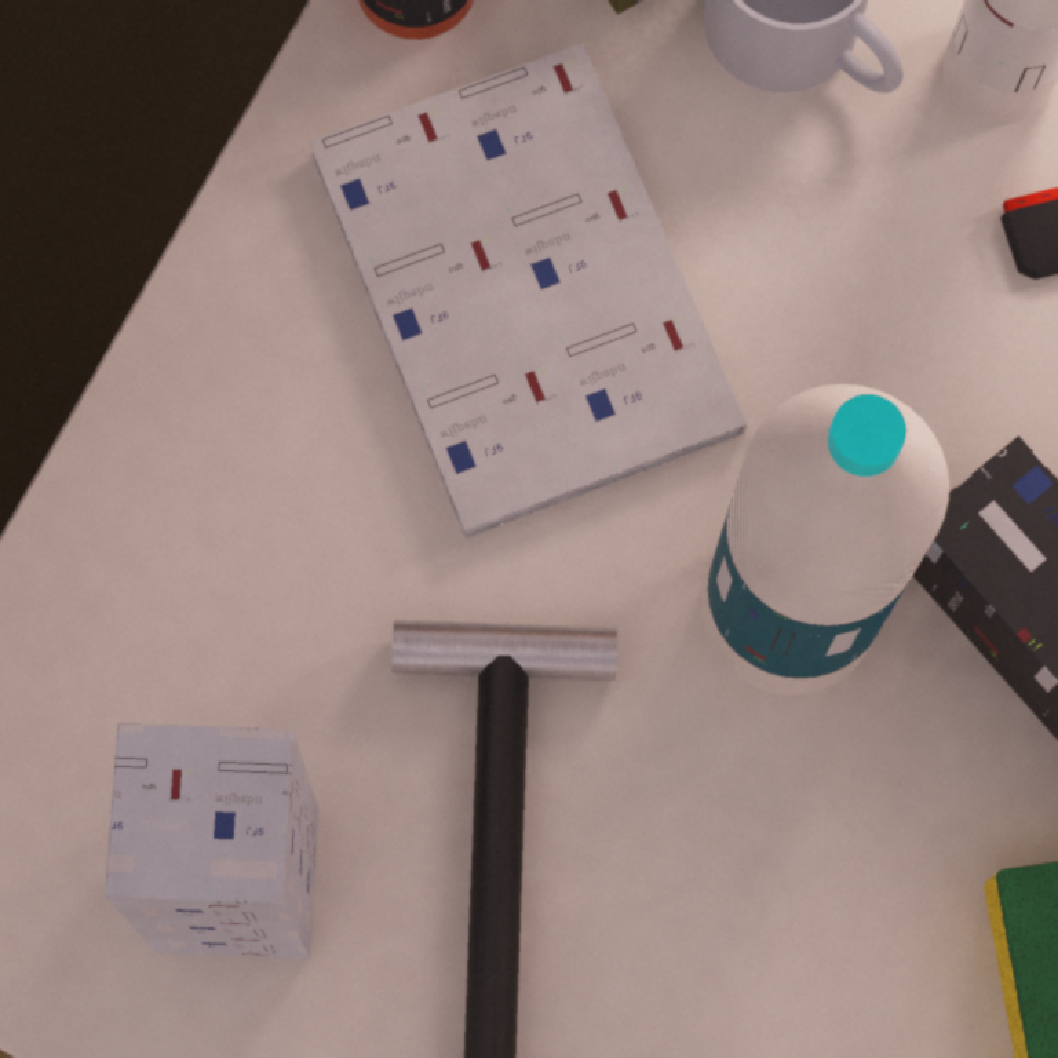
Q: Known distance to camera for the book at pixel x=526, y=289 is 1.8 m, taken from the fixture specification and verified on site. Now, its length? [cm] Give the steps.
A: Depth = 180.0 cm (from the question)
Edge pixels: (449, 91), (606, 483)
Size in pixels = sqrt((606 - 449)^2 + (483 - 91)^2) = 422 px
Focal length ≈ 2930 px
True size = depth * size in pixels / focal length = 180.0 * 422 / 2930 = 25.9 cm
